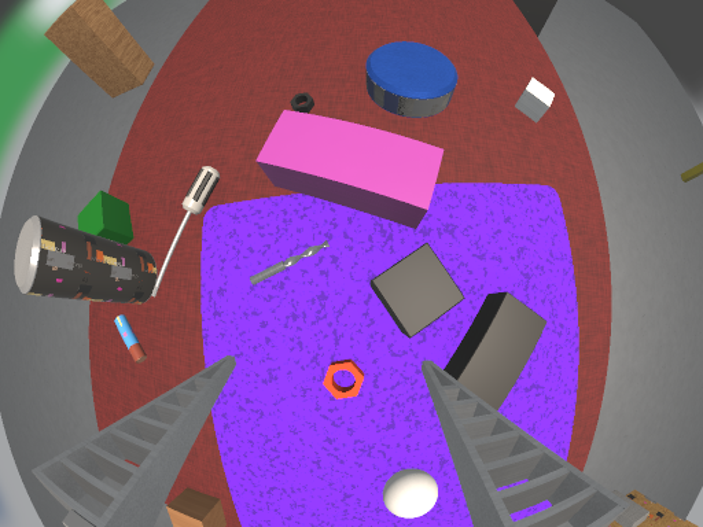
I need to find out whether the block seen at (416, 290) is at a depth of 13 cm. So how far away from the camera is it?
I'd estimate 15.8 cm.

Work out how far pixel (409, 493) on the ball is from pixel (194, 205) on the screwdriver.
roughly 28 cm

